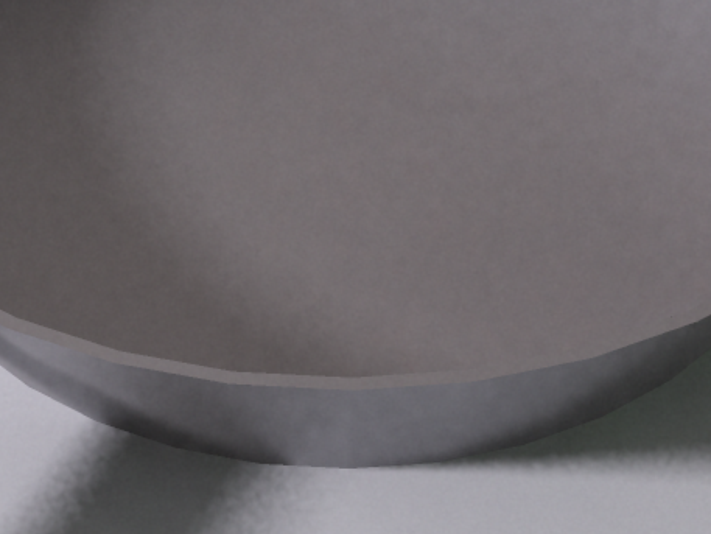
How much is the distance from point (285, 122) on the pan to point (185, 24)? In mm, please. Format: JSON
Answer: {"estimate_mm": 40}
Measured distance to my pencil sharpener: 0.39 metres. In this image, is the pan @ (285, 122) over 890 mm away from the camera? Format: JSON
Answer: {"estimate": false}
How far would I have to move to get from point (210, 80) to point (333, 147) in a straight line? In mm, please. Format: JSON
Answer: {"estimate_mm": 35}
